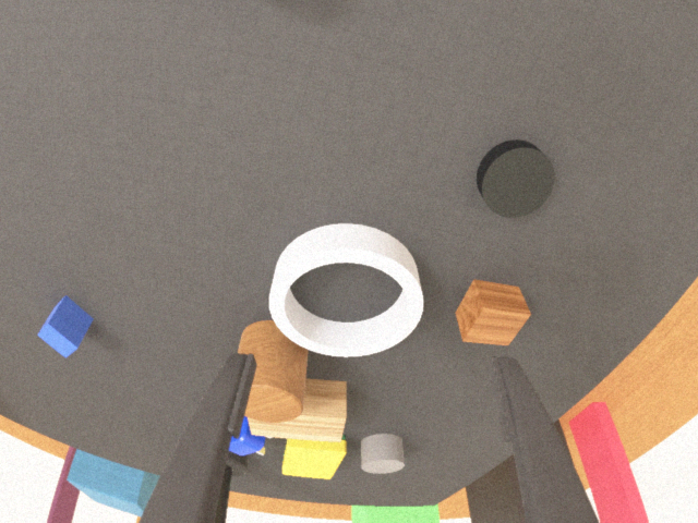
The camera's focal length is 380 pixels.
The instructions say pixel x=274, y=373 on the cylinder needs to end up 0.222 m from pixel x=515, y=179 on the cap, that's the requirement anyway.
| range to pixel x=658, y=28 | 0.127 m. |
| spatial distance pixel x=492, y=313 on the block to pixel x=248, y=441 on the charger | 0.272 m. |
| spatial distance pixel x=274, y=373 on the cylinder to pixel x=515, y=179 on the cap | 0.187 m. |
